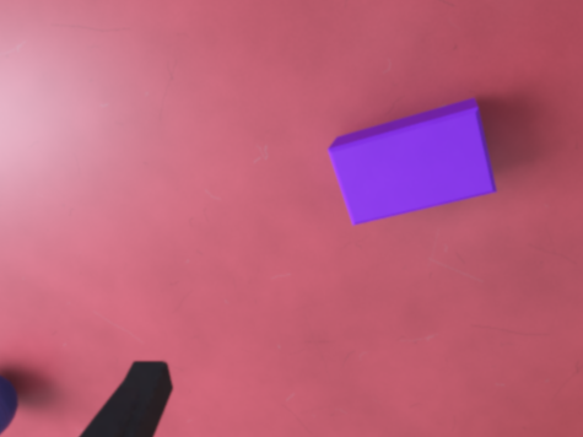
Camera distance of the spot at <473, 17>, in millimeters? 175 mm.
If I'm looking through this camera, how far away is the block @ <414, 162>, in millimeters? 179 mm, roughly.
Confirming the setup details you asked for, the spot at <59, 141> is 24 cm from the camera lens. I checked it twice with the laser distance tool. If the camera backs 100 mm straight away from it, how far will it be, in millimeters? It works out to 340 mm.
